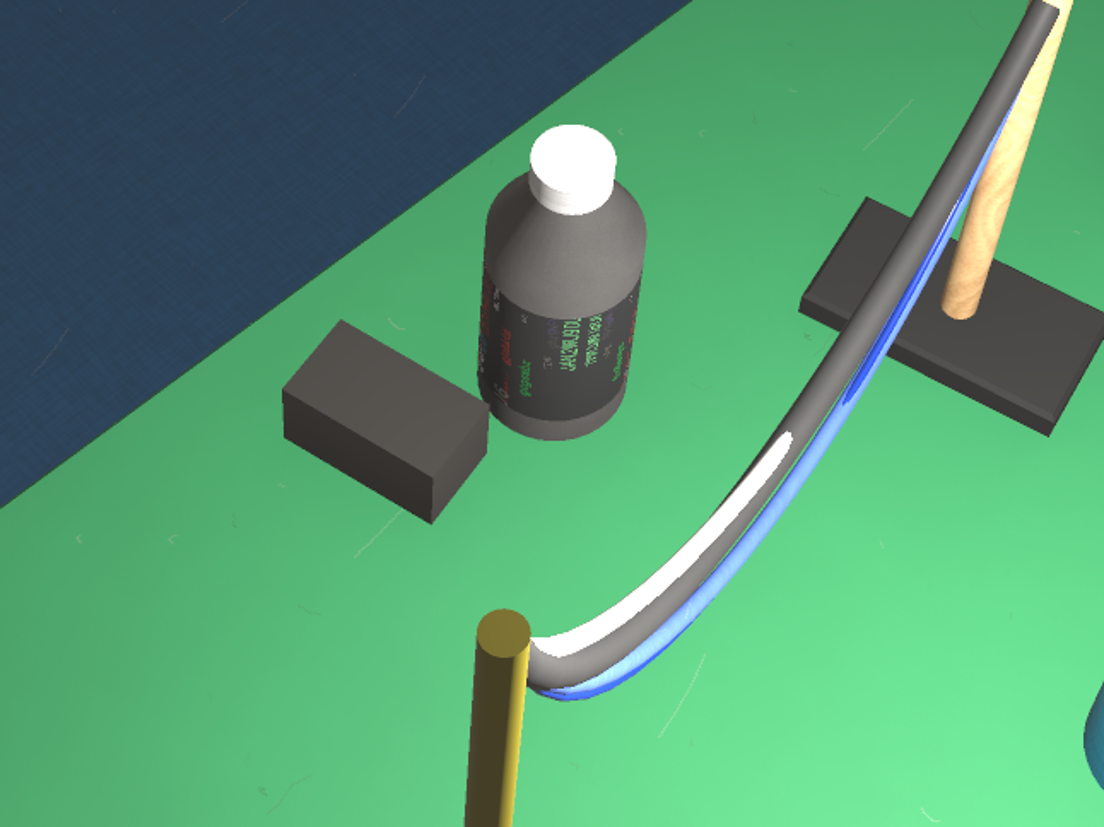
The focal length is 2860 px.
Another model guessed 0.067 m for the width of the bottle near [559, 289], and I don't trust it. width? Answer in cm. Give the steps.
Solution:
Distance ≈ 104.1 cm
Opposite edges: (482, 276), (638, 288)
Size in the image = √((638 − 482)² + (288 − 276)²) = 156 px
Physical size = distance × size in the image / focal length = 104.1 × 156 / 2860 = 5.7 cm
